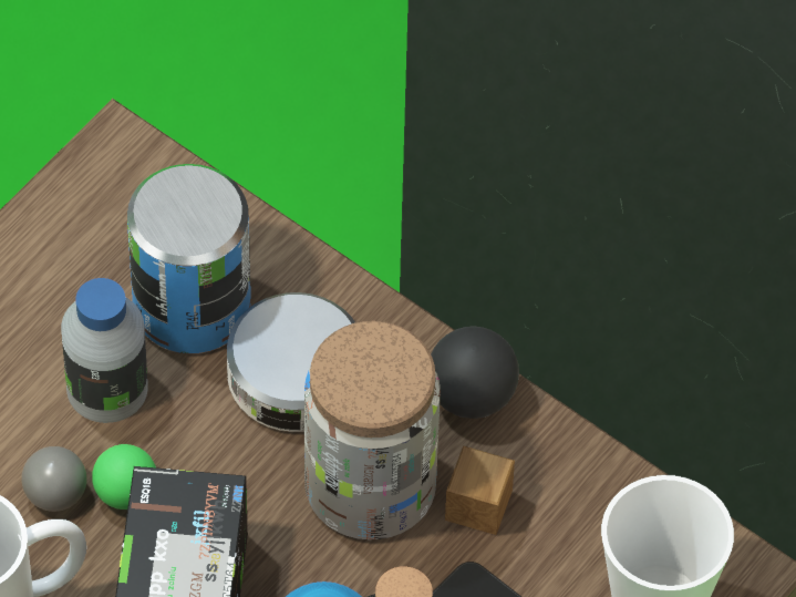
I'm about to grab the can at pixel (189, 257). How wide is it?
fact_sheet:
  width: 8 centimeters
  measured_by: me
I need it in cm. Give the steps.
True size ≈ 8.0 cm (as stated)
No estimate is needed, so the answer is 8.0 cm.
